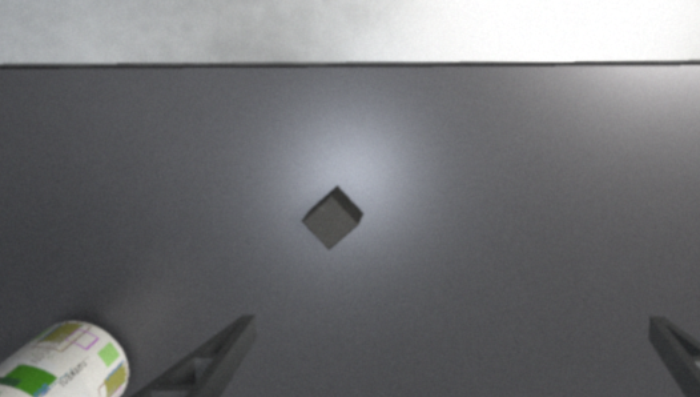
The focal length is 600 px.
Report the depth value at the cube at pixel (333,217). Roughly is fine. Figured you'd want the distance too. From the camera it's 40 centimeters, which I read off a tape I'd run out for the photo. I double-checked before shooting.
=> 40 centimeters
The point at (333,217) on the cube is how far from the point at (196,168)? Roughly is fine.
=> 11 centimeters
